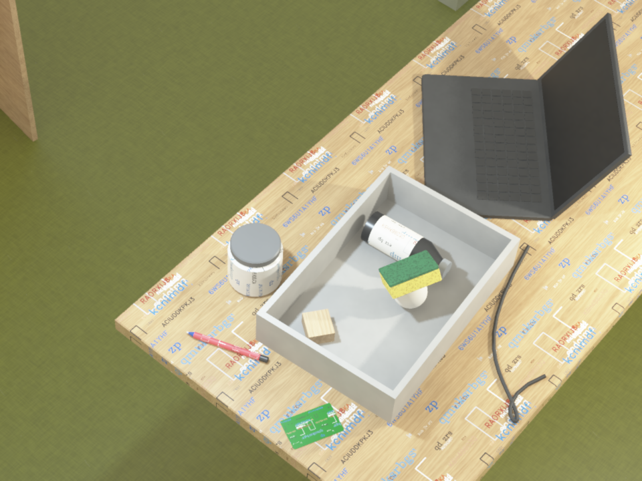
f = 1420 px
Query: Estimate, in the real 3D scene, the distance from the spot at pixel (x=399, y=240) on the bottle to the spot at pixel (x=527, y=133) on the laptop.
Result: 38 centimeters
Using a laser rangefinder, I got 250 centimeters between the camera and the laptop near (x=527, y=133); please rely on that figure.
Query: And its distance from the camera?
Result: 250 centimeters
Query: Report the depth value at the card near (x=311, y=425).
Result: 214 centimeters
